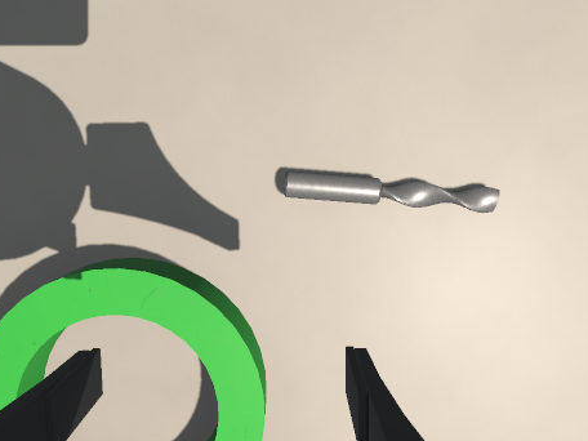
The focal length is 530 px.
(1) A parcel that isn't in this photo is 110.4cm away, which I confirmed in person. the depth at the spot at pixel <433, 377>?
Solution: Measured from the camera, the spot at pixel <433, 377> is 22.4cm away.
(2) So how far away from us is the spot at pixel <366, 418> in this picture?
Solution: The camera depth at the spot at pixel <366, 418> is 10.4cm.
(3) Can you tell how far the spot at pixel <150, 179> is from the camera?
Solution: Along the camera's viewing axis, the spot at pixel <150, 179> is 21.3cm out.
